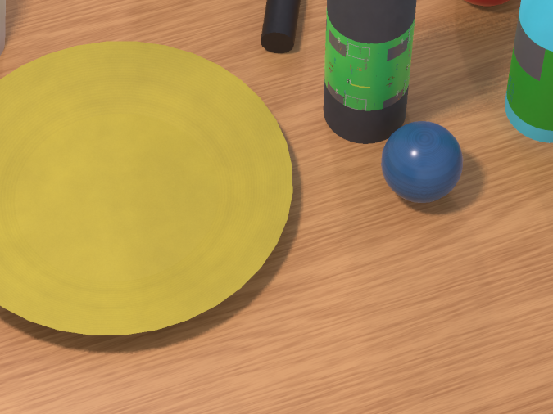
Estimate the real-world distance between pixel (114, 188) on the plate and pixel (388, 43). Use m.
0.22 metres.
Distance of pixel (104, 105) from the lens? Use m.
1.44 metres.
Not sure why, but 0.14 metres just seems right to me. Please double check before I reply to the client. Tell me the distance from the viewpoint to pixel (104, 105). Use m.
1.44 metres.
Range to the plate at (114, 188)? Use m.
1.41 metres.
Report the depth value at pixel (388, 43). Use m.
1.34 metres.
